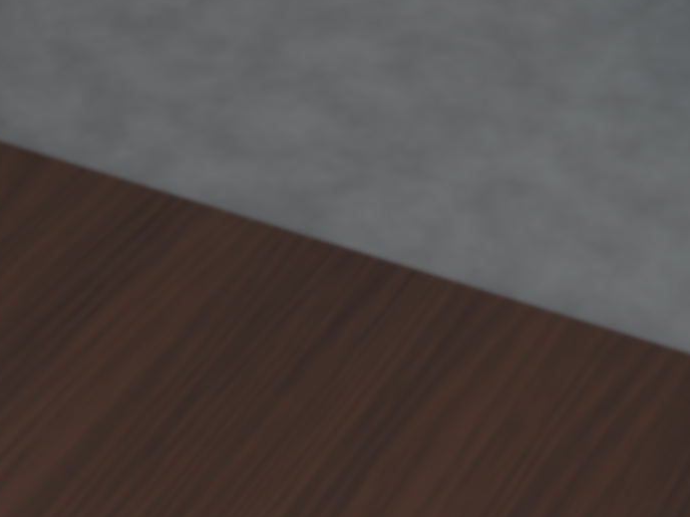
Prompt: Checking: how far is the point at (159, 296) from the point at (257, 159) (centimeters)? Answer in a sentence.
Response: Measured point to point, the point at (159, 296) and the point at (257, 159) are 136.3 cm apart.

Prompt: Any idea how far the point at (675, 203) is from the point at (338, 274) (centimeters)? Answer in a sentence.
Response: The direct distance between the point at (675, 203) and the point at (338, 274) works out to 130 cm.

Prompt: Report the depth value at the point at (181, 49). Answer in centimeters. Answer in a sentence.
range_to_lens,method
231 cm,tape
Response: The distance from the camera to the point at (181, 49) is 231 cm.

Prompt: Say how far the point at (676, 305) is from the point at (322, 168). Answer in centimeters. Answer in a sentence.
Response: The vector from the point at (676, 305) to the point at (322, 168) has a length of 42.3 cm.

